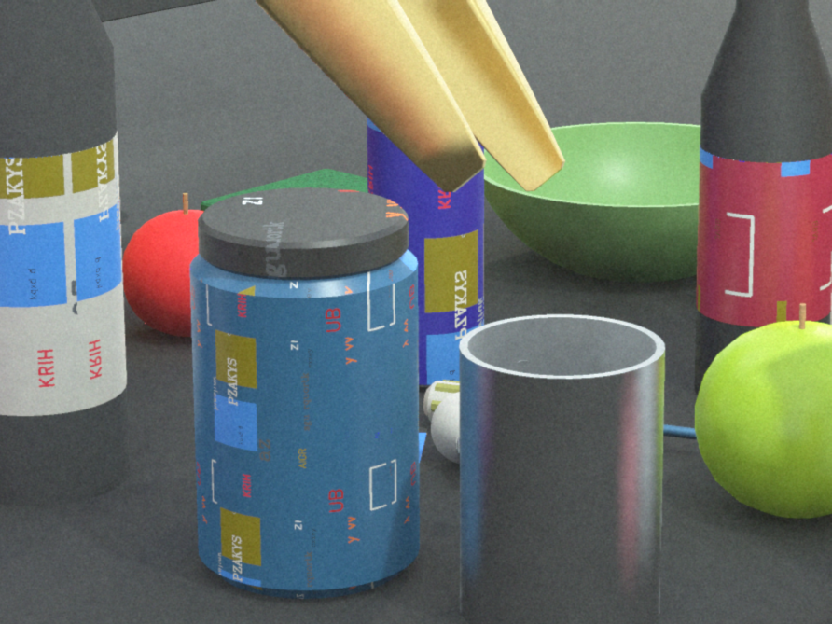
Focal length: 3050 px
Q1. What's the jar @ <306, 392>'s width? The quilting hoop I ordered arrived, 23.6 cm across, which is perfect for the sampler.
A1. 8.6 cm

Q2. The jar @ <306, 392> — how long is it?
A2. 16 cm

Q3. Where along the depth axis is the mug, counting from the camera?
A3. 110.4 cm

